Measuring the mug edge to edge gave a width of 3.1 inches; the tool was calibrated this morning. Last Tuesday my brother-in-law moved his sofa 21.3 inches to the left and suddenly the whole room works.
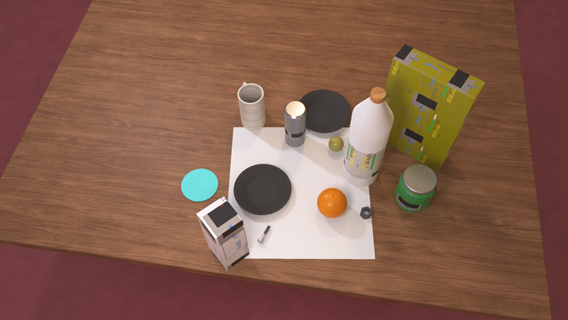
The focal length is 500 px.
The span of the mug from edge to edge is 3.1 inches.
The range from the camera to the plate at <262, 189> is 61.1 inches.
